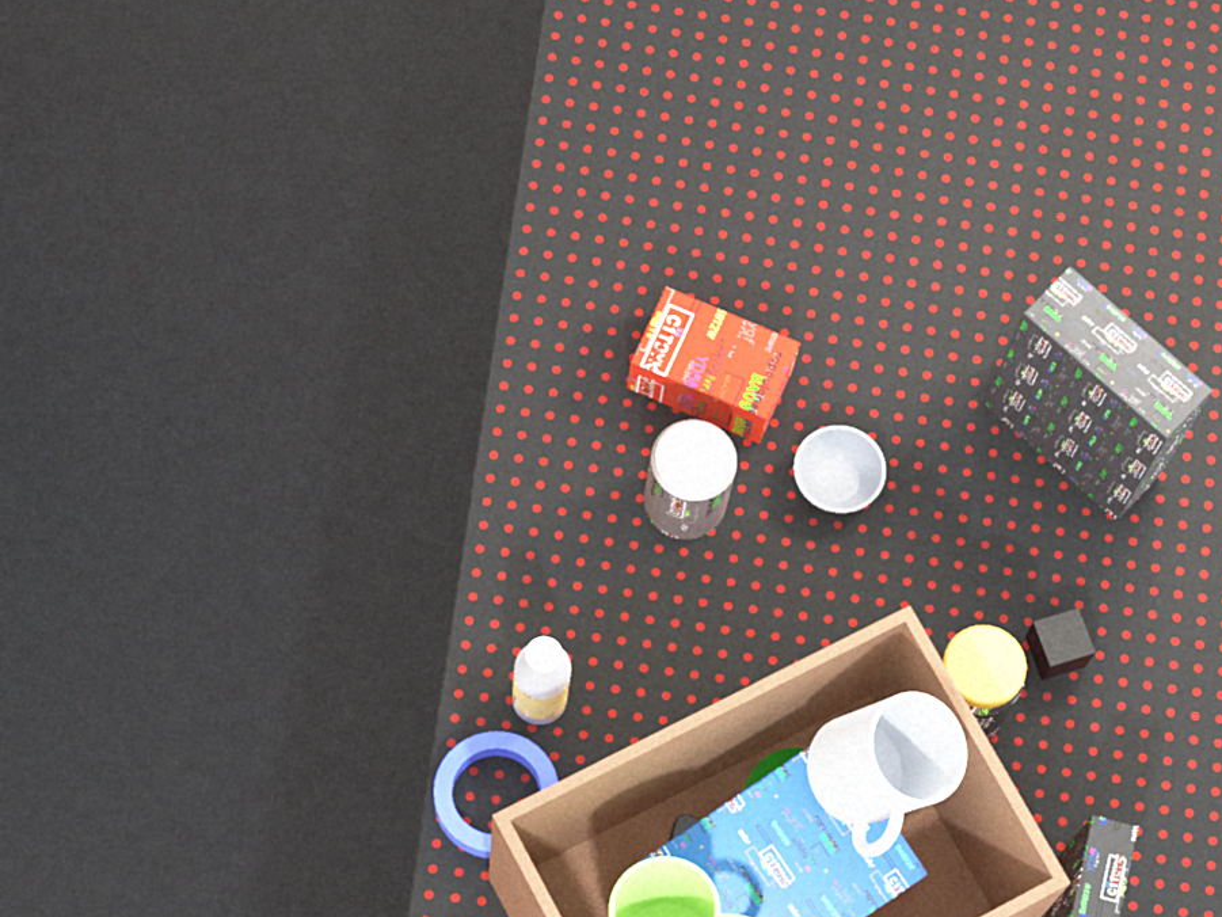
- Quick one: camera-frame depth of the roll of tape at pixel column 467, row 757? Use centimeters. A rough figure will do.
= 261
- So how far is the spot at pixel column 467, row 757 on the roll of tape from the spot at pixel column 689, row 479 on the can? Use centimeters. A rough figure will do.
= 30
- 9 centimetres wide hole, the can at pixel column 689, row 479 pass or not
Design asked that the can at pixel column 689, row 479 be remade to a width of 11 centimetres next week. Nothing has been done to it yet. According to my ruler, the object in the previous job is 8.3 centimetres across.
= yes
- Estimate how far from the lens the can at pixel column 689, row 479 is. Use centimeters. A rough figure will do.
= 263
